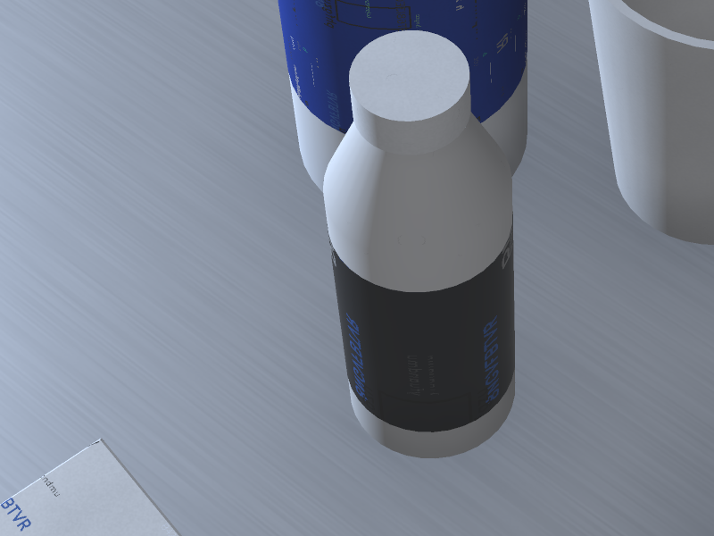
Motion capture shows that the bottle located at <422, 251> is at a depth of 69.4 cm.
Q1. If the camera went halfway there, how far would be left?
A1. 34.7 cm

